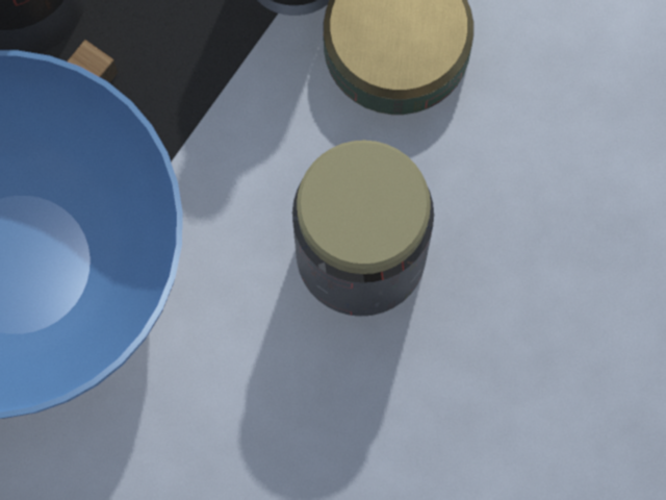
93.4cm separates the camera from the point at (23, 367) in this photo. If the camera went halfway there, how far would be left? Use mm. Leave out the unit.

467

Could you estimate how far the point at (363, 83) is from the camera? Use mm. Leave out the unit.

954

